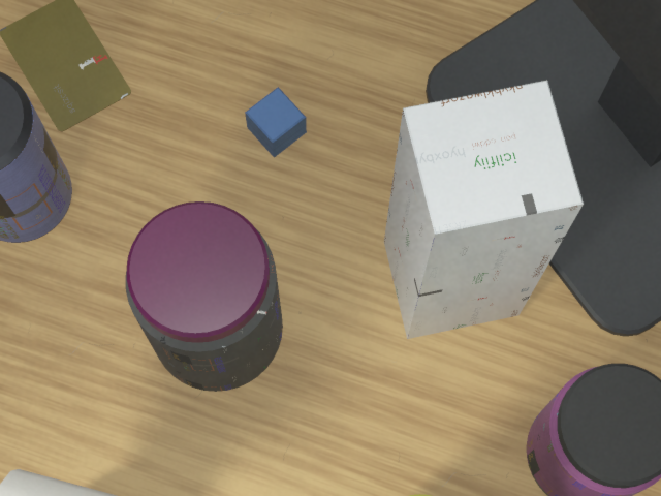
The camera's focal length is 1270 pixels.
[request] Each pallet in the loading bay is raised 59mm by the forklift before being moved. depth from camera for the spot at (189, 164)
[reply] 817mm
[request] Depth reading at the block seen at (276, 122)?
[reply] 797mm
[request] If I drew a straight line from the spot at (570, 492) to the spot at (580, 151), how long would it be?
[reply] 227mm
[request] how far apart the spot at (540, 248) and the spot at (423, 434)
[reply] 171mm
